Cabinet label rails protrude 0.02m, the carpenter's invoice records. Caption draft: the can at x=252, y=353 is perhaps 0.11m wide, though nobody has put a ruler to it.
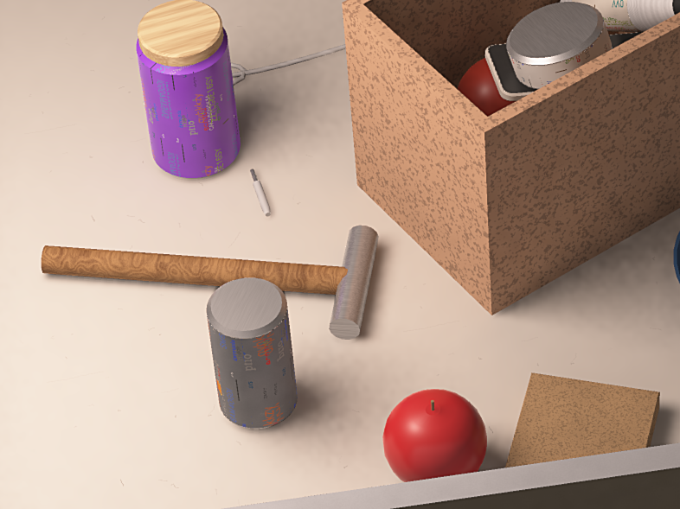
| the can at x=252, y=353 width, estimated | 0.07m |
